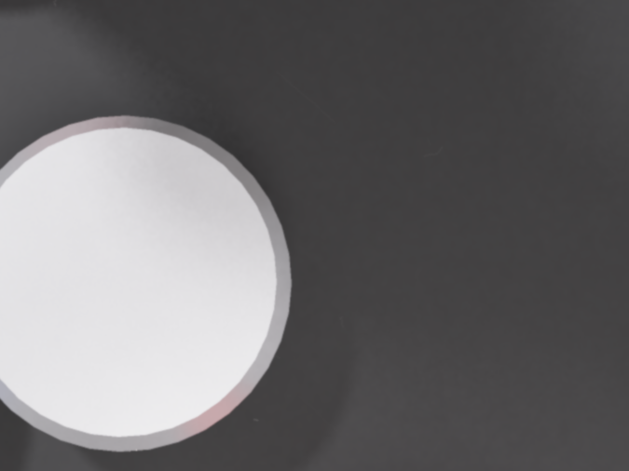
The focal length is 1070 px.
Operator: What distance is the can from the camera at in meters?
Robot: 0.266 m
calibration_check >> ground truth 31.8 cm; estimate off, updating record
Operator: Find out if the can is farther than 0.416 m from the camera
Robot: no
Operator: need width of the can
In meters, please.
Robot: 0.1 m
